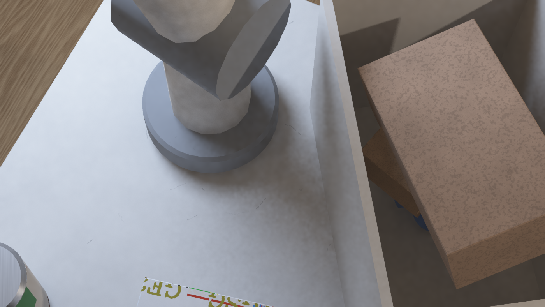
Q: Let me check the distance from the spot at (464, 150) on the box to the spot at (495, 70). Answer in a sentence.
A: Taking depth into account, the spot at (464, 150) on the box and the spot at (495, 70) are 7.9 cm apart.
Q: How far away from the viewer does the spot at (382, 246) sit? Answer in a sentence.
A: The spot at (382, 246) has a depth from the camera of 96.7 cm.
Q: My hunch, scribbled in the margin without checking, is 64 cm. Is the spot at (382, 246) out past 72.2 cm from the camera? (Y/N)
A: Y.
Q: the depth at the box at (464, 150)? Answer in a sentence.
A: The distance between the lens and the box at (464, 150) is 75.8 cm.
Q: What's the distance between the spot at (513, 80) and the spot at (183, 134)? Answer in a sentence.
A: The Euclidean distance from the spot at (513, 80) to the spot at (183, 134) measures 33.2 cm.
